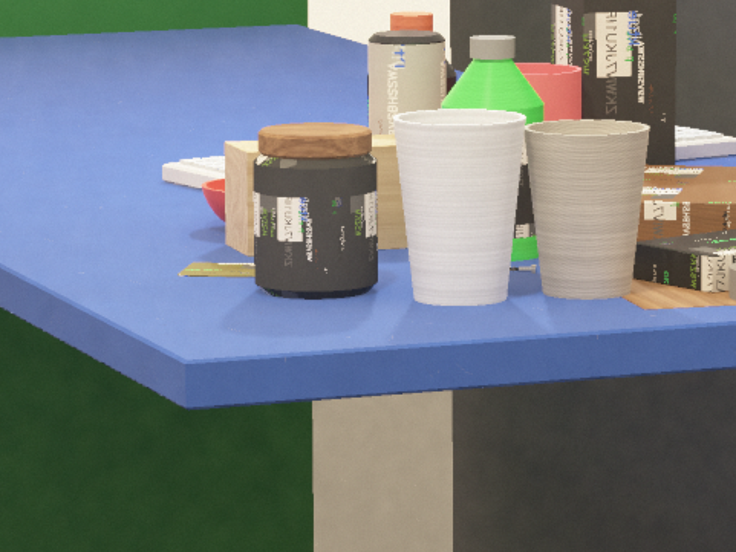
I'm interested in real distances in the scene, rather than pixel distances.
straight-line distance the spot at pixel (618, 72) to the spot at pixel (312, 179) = 1.4 ft.
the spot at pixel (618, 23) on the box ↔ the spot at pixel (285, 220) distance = 1.4 ft.
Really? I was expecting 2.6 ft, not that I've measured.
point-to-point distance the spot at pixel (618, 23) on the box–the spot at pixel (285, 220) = 1.4 ft.
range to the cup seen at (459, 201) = 9.6 ft.
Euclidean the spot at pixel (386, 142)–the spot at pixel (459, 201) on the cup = 0.9 ft.
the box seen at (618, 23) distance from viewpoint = 10.8 ft.
